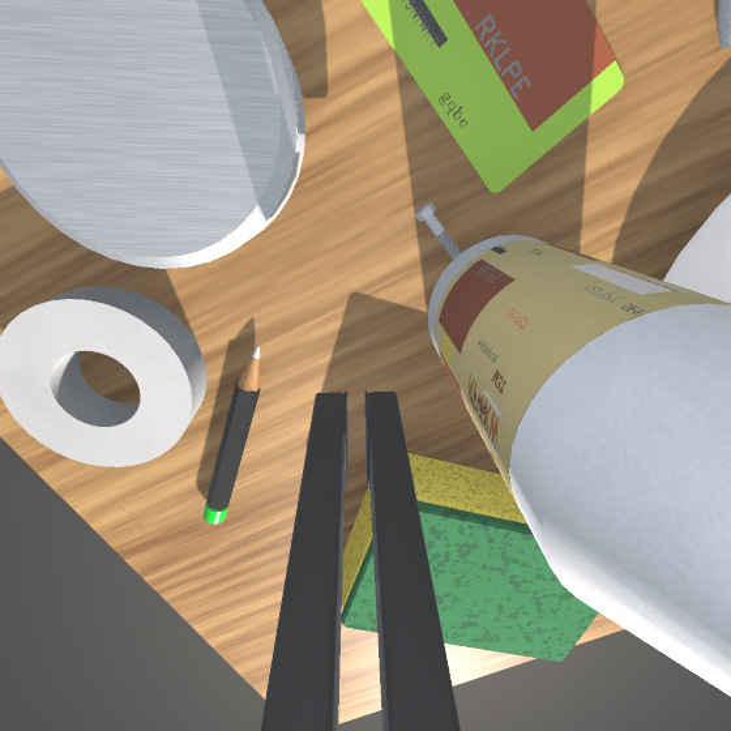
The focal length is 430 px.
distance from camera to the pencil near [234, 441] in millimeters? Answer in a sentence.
The range from the camera to the pencil near [234, 441] is 183 mm.
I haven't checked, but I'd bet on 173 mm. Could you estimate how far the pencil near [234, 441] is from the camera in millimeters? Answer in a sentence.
The pencil near [234, 441] sits 183 mm from the camera.
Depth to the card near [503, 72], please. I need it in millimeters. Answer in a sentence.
Measured from the camera, the card near [503, 72] is 141 mm away.
